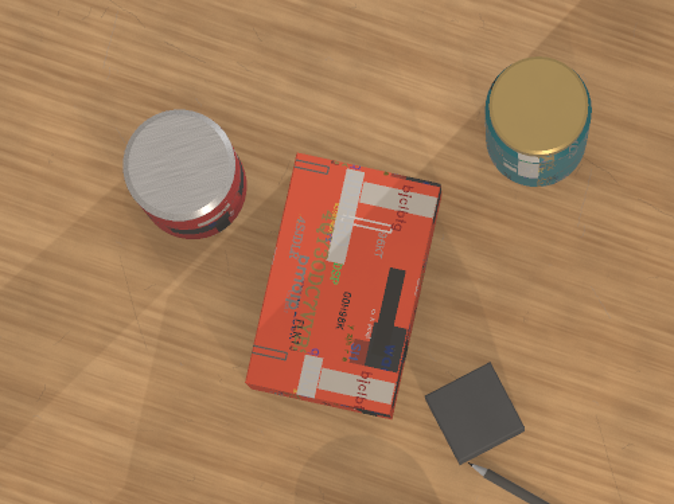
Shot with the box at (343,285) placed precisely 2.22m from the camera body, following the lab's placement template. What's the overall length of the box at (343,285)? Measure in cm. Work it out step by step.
Distance ≈ 222.0 cm (given)
Endpoints: (318, 402), (370, 168)
Apparent span = √((370 − 318)² + (402 − 168)²) = 240 px
Focal length ≈ 3310 px
True span = distance × apparent span / focal length = 222.0 × 240 / 3310 = 16.1 cm
